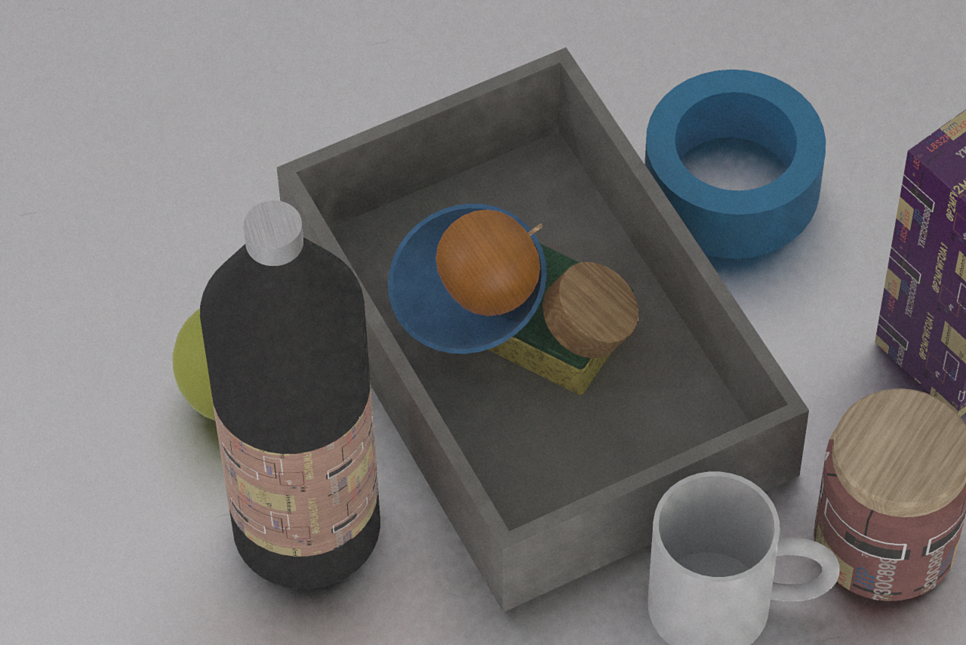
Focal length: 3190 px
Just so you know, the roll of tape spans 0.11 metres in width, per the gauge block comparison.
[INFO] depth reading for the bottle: 1.66 metres
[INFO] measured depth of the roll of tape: 1.98 metres
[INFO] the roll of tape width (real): 0.11 metres
